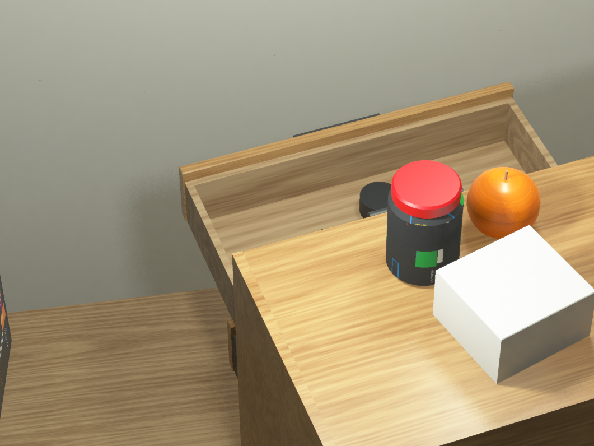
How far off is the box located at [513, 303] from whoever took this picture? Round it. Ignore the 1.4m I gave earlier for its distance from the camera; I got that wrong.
1.7m.
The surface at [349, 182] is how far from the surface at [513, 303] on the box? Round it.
0.5m.
